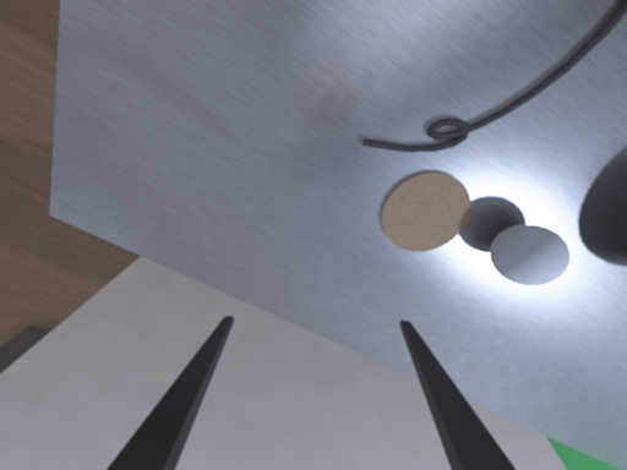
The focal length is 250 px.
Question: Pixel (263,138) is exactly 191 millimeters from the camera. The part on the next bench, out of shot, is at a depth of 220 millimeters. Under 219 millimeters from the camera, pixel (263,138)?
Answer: yes

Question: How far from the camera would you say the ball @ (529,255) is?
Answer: The depth is 179 millimeters.

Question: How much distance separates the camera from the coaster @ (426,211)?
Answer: It's 208 millimeters away.

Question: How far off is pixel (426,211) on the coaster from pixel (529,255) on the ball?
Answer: It comes to 75 millimeters.

